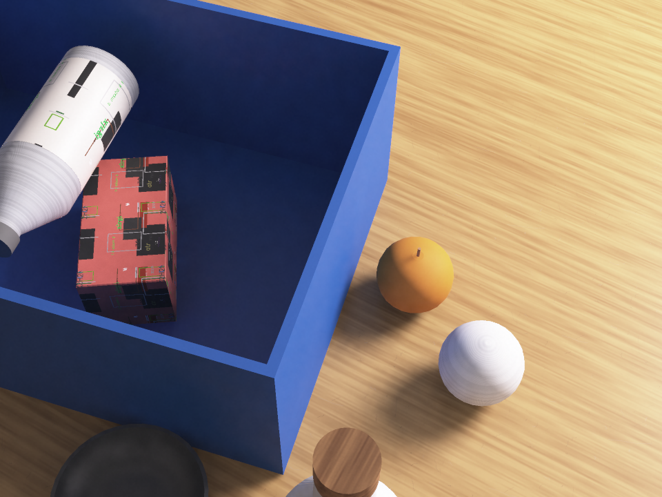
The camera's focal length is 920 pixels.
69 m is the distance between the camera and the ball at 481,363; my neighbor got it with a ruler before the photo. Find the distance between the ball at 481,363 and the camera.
Roughly 69 cm. The 69 m figure must have the wrong number or unit.
